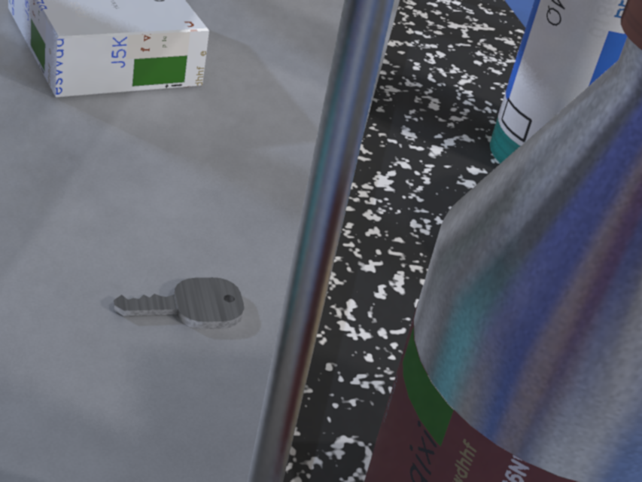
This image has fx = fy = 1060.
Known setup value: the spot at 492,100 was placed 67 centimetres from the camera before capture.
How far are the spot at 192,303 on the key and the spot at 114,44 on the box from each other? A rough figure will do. 18 centimetres
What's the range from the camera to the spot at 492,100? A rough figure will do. 67 centimetres
